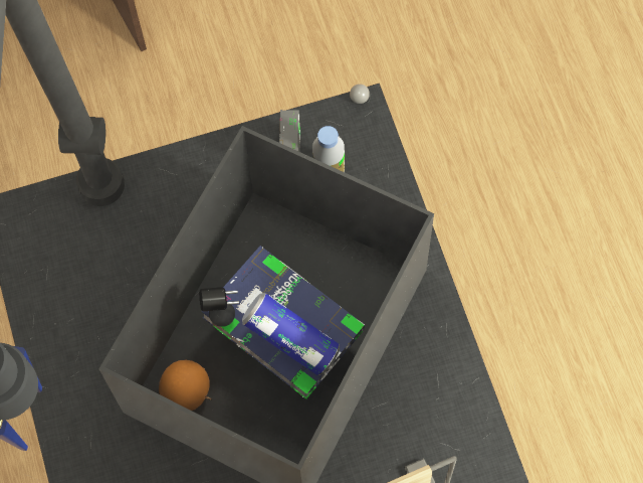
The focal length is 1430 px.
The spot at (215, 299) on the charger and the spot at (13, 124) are 4 feet apart.
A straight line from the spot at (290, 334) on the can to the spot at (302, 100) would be 4 feet long.
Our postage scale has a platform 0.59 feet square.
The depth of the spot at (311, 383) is 7 feet.
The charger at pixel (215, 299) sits 6 feet from the camera.
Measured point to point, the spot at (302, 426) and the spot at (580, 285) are 4 feet apart.
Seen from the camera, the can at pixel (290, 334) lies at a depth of 6 feet.
